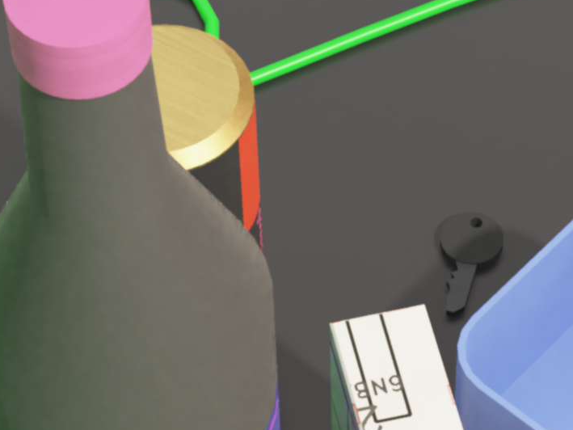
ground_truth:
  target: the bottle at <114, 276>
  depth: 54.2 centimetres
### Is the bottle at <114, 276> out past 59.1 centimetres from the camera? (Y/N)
N.

